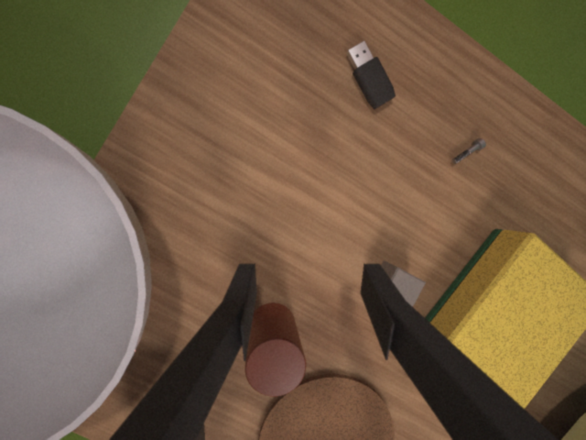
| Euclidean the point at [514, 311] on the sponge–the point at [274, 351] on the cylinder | 5.8 inches |
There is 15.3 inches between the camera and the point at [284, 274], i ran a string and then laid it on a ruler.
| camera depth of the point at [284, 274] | 15.3 inches |
